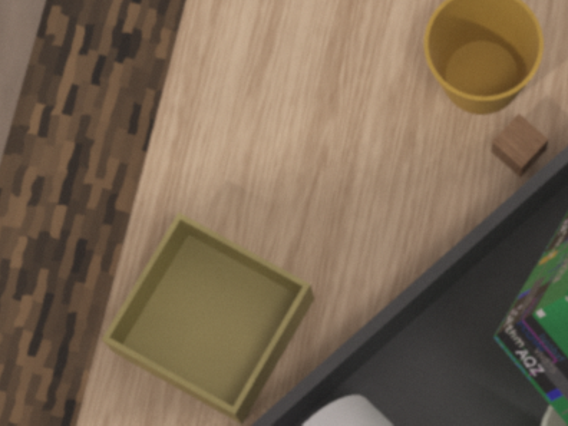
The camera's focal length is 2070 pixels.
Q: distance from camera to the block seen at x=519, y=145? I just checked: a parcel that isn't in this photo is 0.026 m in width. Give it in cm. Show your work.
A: Physical size ≈ 3.2 cm
Edge pixels: (503, 131), (536, 160)
Size in pixels = √((536 - 503)² + (160 - 131)²) = 44 px
Depth = focal length × physical size / size in pixels = 2070 × 3.2 / 44 = 150.5 cm
